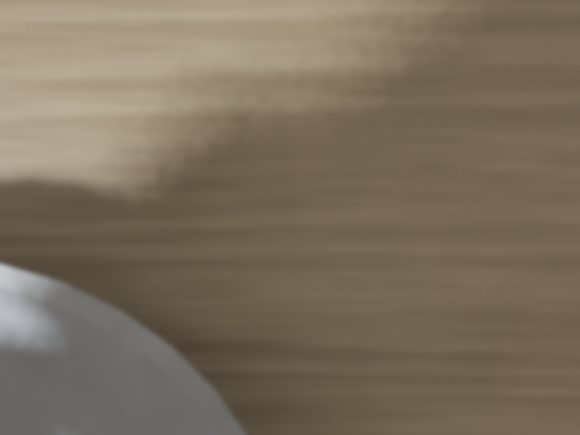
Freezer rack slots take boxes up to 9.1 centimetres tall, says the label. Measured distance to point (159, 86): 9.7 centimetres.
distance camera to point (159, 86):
9.7 centimetres.
